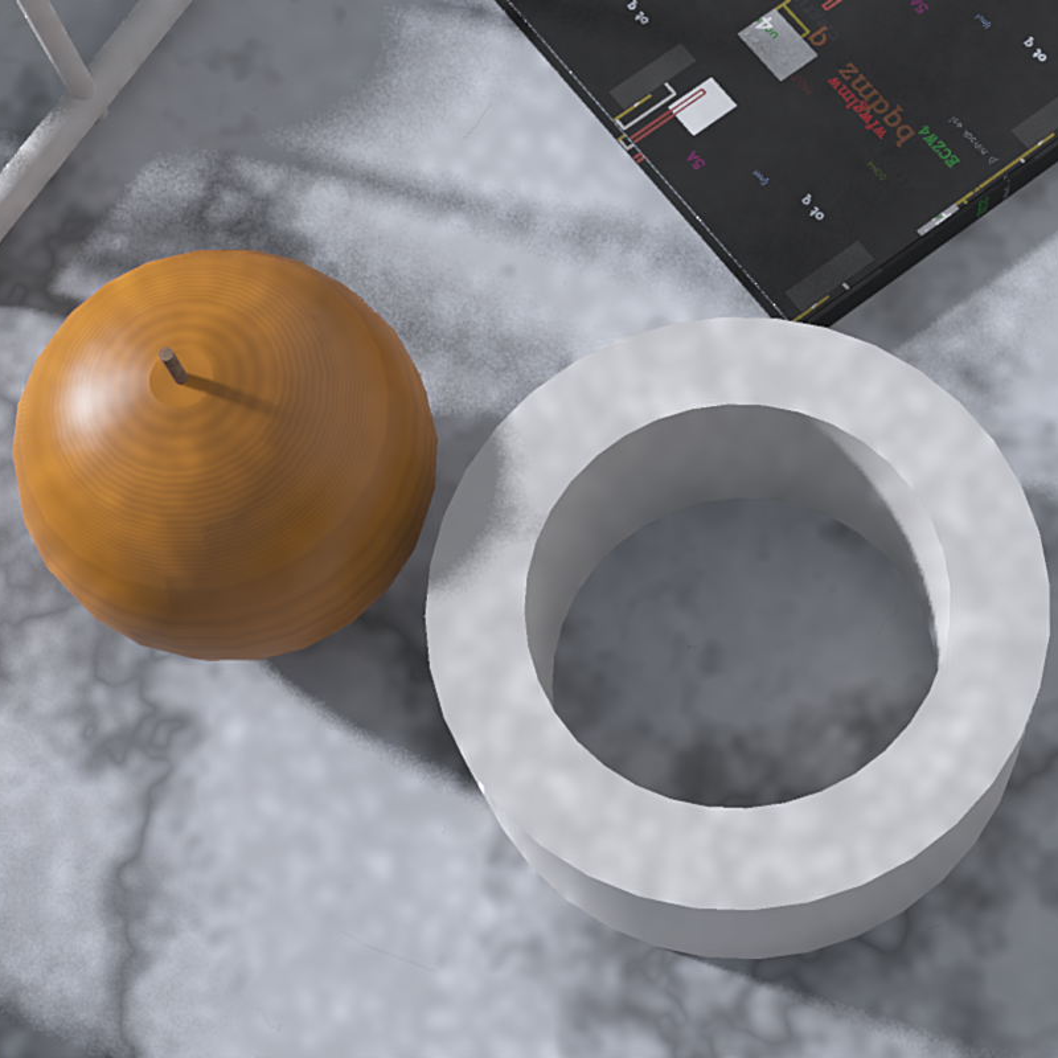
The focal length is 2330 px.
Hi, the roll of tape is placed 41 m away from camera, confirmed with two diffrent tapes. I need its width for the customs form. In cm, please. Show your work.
41 m can't be right, so I'll go by the picture.
Distance ≈ 41.3 cm
Edges: (471, 771), (1024, 494)
Size in the image = √((1024 - 471)² + (771 - 494)²) = 618 px
Real size = distance · size in the image / focal length = 41.3 · 618 / 2330 = 11.0 cm
